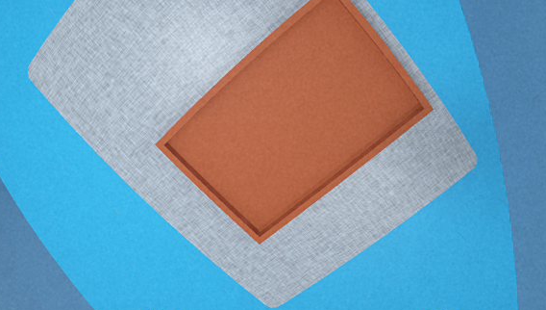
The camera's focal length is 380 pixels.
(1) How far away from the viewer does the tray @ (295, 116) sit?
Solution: 16.2in.
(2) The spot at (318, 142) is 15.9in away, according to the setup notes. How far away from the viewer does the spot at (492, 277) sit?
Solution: Depth: 18.4in.
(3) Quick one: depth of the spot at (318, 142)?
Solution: I'll go with the given 15.9in.
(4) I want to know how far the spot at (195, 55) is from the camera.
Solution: 14.9in.
